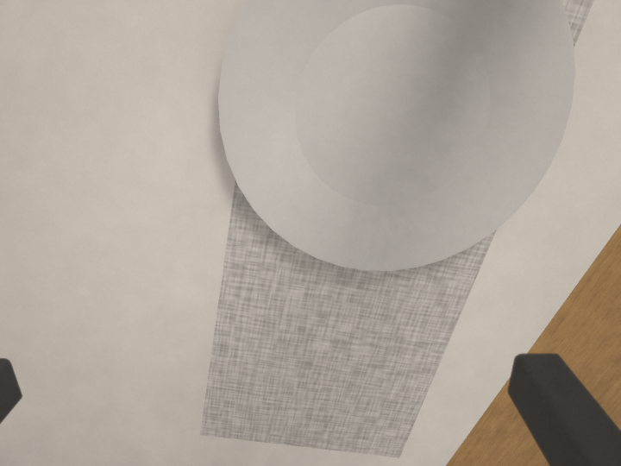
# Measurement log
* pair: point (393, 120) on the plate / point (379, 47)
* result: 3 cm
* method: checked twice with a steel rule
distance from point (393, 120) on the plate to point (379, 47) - 3 cm
